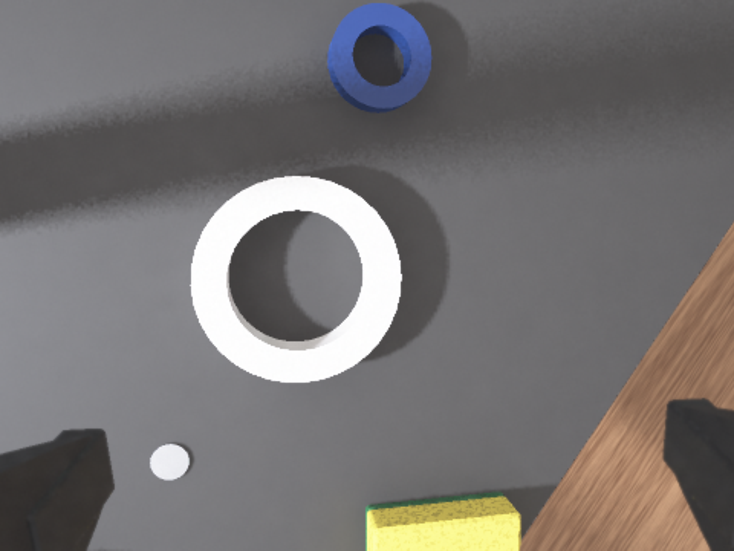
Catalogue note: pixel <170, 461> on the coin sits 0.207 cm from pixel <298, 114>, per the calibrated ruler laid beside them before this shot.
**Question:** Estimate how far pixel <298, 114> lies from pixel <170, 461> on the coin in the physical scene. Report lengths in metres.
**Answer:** Roughly 0.207 meters. The 0.207 cm figure must have the wrong number or unit.

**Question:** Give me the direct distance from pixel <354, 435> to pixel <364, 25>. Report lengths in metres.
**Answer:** Approx. 0.233 meters.

